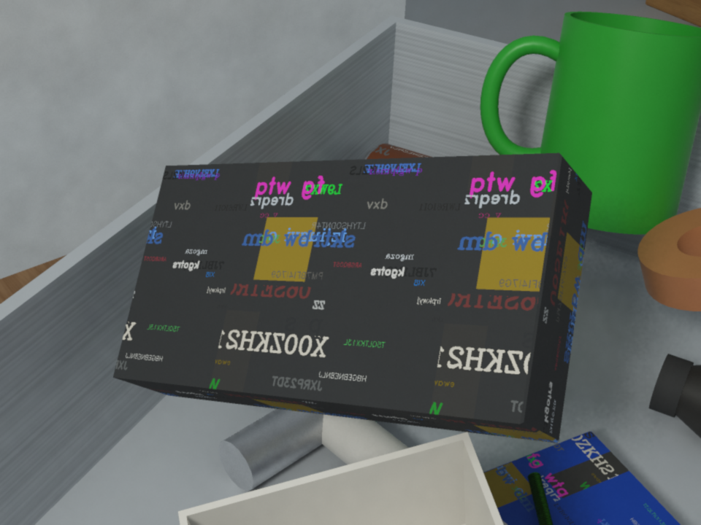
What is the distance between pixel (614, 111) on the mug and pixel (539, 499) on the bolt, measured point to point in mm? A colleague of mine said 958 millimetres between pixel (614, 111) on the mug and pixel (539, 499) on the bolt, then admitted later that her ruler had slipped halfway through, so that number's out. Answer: I'd say 197 millimetres.
